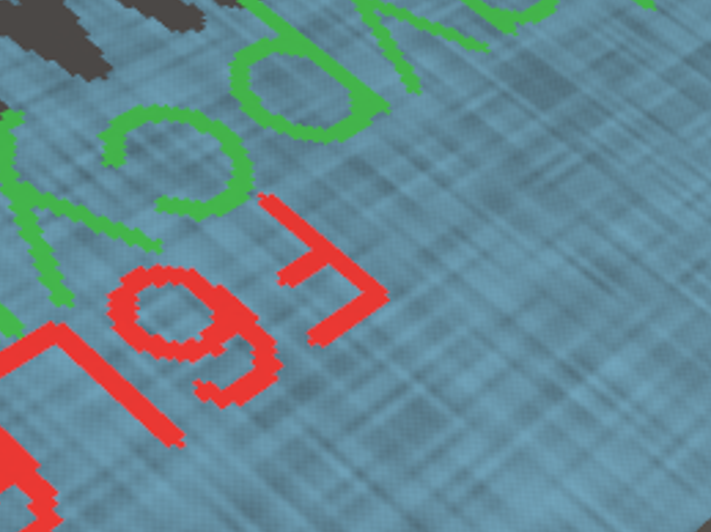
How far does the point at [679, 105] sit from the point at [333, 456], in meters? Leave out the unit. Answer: 0.063
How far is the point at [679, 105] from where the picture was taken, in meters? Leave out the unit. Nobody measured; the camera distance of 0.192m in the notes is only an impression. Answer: 0.198
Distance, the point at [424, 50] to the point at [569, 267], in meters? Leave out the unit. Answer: 0.03
